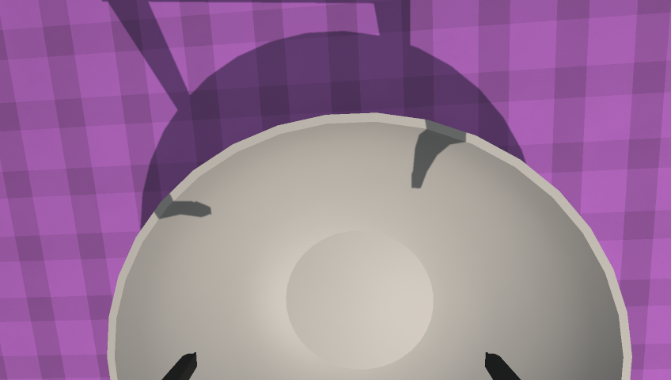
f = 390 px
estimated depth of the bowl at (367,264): 21 centimetres.
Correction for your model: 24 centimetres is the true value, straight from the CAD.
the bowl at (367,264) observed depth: 24 centimetres.
